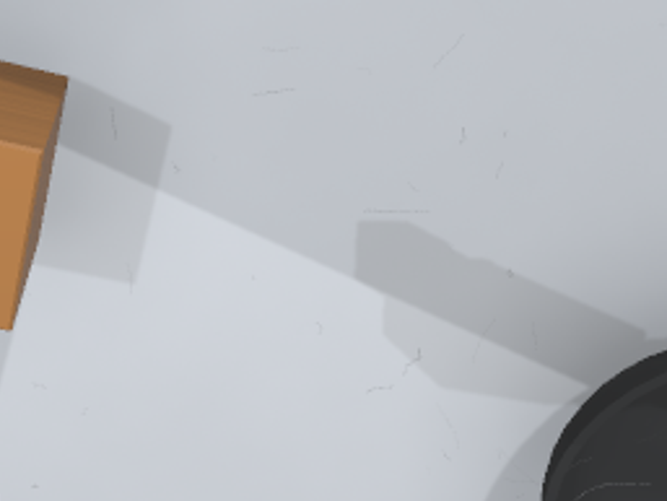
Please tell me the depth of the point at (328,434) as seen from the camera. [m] 0.3 m
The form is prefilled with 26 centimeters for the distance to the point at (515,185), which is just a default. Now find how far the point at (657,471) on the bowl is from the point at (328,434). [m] 0.093 m
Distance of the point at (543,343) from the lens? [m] 0.292 m
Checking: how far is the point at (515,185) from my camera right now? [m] 0.269 m
